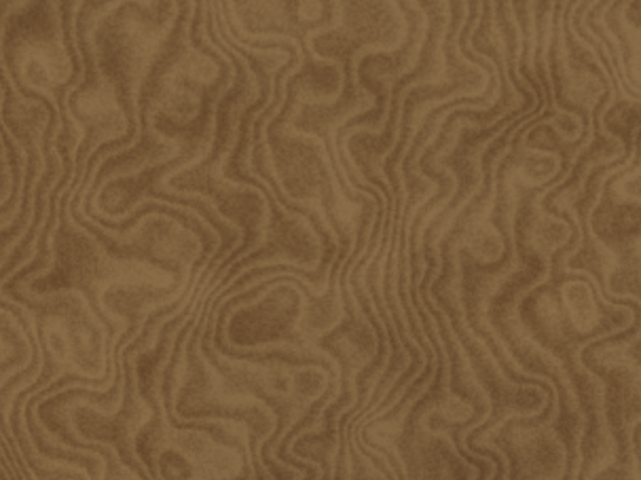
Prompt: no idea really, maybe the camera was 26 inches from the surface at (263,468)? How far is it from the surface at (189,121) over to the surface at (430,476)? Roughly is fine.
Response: 4 inches

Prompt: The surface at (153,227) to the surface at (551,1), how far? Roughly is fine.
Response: 4 inches

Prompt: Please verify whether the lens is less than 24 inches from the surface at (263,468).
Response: Yes

